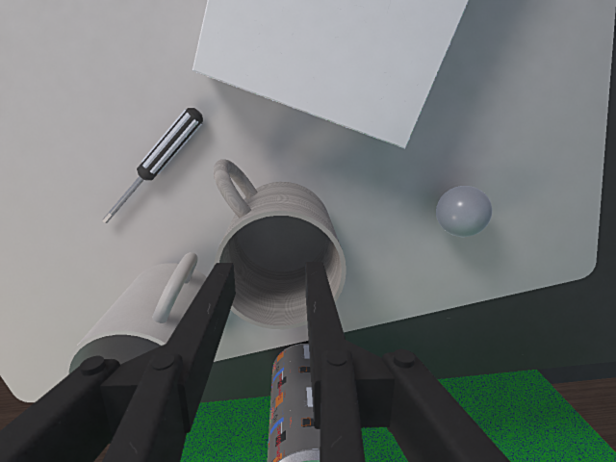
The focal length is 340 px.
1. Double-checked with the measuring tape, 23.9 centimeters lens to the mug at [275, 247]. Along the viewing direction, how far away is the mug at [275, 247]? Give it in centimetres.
23.9cm.
